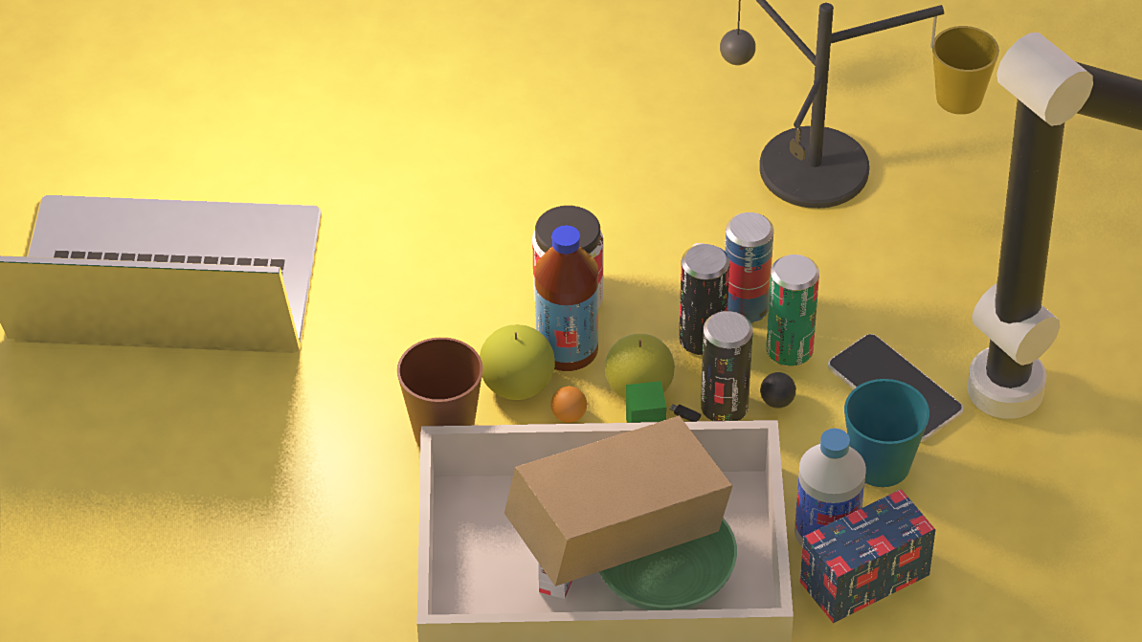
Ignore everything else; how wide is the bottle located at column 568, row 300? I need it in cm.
7 centimetres

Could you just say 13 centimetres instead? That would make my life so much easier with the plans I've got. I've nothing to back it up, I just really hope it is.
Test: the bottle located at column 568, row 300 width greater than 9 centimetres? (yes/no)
no

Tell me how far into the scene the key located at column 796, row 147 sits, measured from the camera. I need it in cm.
346 centimetres

